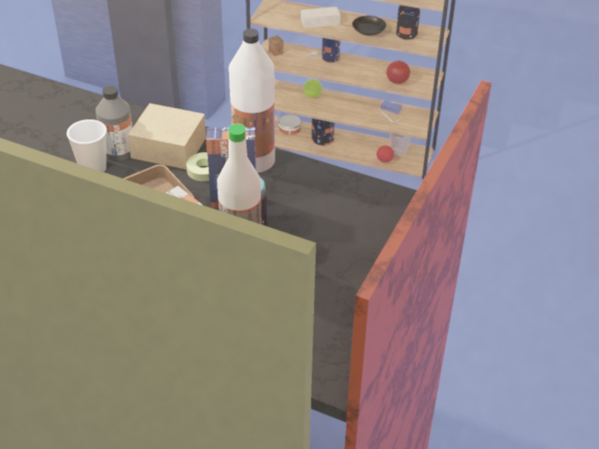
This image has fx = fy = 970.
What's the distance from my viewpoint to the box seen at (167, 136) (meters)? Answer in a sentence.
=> The camera sees the box seen at (167, 136) at a depth of 2.01 metres.
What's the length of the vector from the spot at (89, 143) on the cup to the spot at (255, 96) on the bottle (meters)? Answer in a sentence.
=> The 3D distance between the spot at (89, 143) on the cup and the spot at (255, 96) on the bottle comes to 0.35 metres.
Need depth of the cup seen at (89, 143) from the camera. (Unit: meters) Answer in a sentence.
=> The z-distance from the camera to the cup seen at (89, 143) is 1.94 metres.
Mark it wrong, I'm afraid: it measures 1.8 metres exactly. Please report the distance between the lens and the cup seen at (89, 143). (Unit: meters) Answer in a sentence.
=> The distance from the camera to the cup seen at (89, 143) is 1.8 metres.
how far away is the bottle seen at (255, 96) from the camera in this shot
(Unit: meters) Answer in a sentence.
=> The z-distance from the camera to the bottle seen at (255, 96) is 1.76 metres.
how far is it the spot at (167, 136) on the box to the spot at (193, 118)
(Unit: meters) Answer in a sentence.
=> The vector from the spot at (167, 136) on the box to the spot at (193, 118) has a length of 0.07 metres.
